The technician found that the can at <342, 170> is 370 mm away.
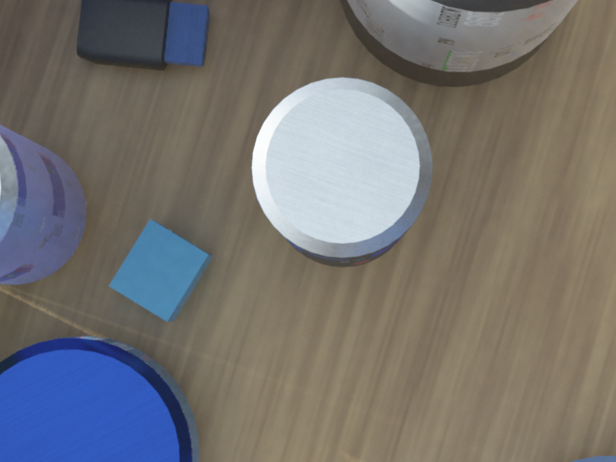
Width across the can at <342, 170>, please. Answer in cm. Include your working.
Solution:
Distance ≈ 37.0 cm (from the question)
Edges: (278, 104), (406, 232)
Size in pixels = √((406 - 278)² + (232 - 104)²) = 181 px
Focal length ≈ 1600 px
True size = distance × size in pixels / focal length = 37.0 × 181 / 1600 = 4.2 cm
